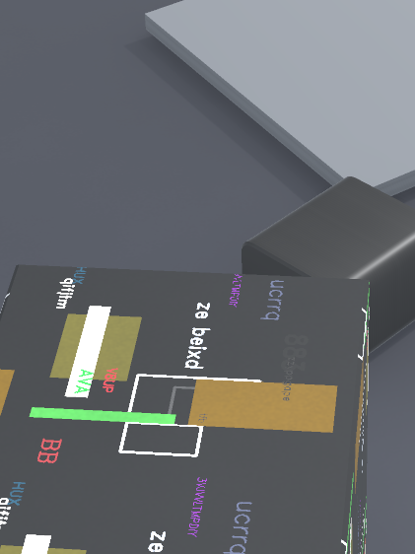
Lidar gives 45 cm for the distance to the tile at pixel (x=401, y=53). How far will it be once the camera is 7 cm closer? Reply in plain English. That would be 38 cm.
